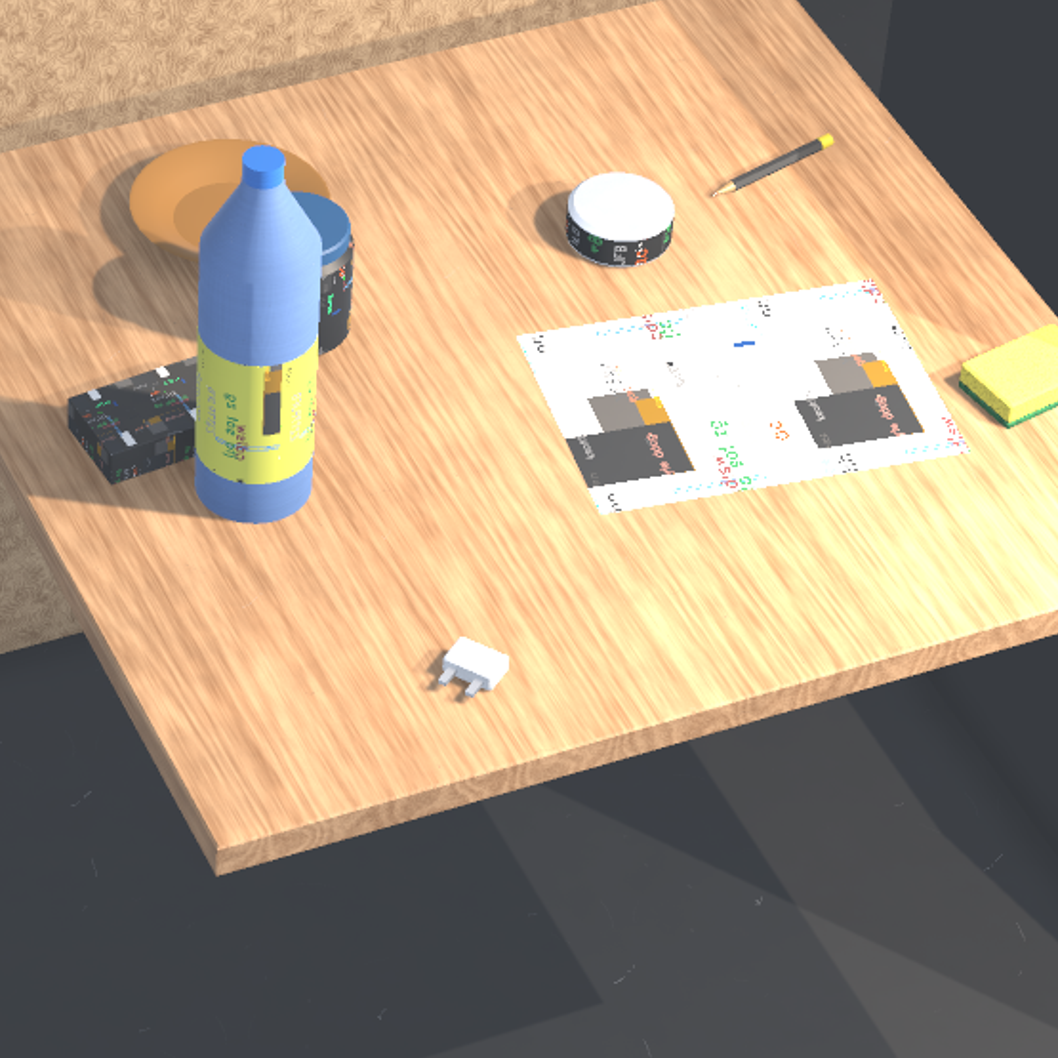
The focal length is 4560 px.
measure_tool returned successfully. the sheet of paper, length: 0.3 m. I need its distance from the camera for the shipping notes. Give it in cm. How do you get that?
Actual size ≈ 30.0 cm, as given
Edge pixels: (559, 425), (920, 365)
Size in pixels = √((920 − 559)² + (425 − 365)²) = 366 px
Depth = focal length × actual size ÷ size in pixels = 4560 × 30.0 ÷ 366 = 373.8 cm
